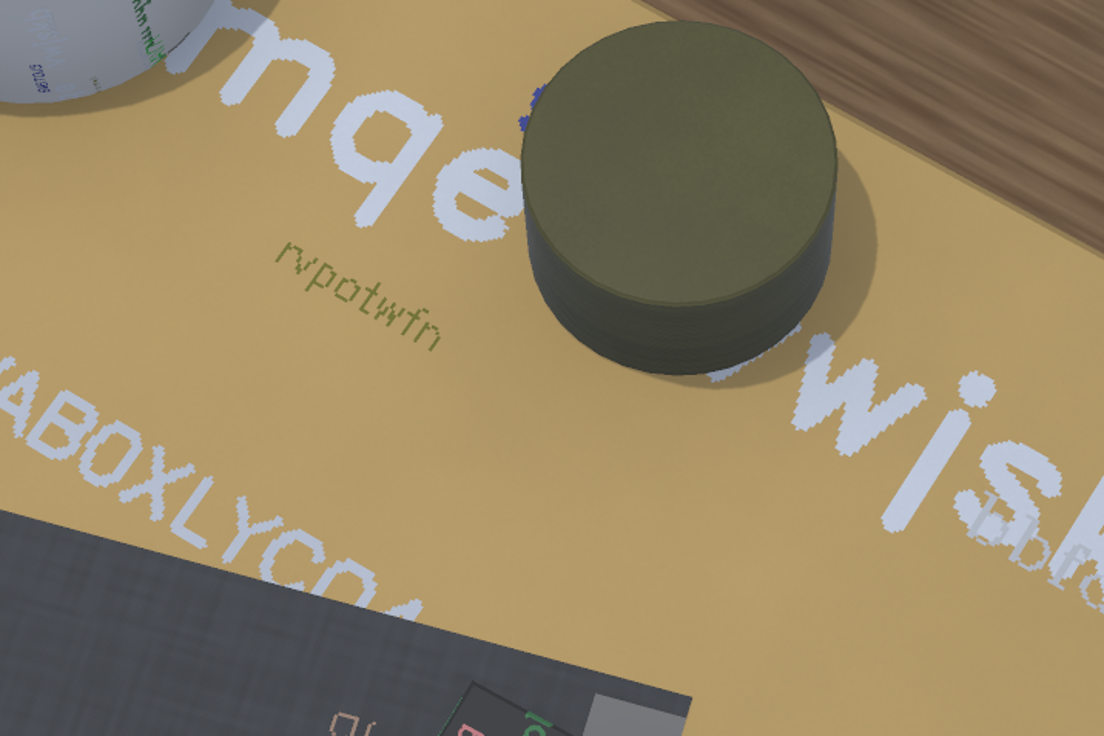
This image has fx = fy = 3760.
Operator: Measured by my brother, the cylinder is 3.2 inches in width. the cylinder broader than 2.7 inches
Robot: Yes
